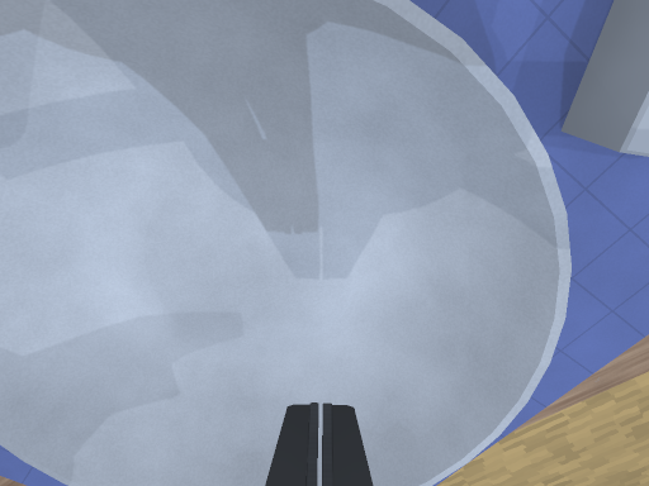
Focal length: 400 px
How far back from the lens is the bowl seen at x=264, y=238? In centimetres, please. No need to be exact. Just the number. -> 14
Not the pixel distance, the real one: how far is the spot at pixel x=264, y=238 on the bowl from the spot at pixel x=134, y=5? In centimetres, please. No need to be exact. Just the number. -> 8
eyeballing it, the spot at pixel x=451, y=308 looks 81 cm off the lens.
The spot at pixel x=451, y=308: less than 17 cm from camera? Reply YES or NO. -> YES.
